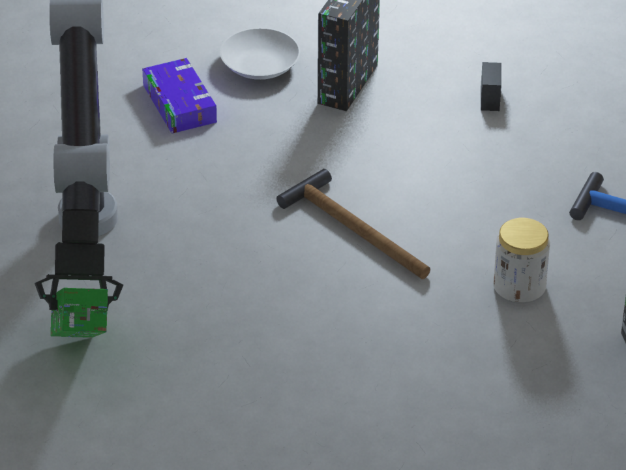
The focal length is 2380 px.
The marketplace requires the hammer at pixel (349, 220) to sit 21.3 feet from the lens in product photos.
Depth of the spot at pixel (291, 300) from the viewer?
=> 13.3 feet.
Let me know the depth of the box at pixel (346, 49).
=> 14.2 feet.
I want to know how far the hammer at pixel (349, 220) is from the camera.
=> 13.7 feet.
